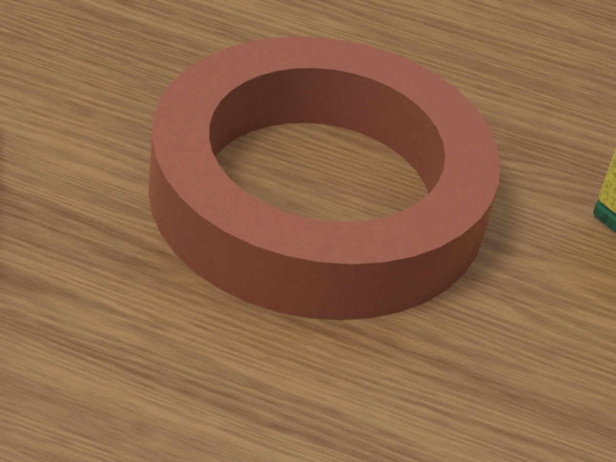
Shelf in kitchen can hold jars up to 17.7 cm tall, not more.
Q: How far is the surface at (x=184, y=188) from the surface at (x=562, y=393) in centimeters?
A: 12.8 cm
